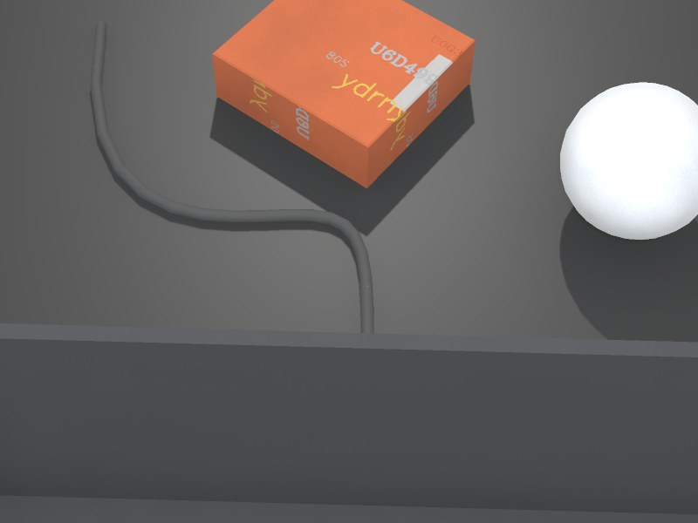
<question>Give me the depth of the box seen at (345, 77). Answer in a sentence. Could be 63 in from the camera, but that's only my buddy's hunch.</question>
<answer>The camera is separated from the box seen at (345, 77) by 22.8 in.</answer>
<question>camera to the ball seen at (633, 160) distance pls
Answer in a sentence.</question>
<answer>The ball seen at (633, 160) is at a depth of 20.4 in.</answer>
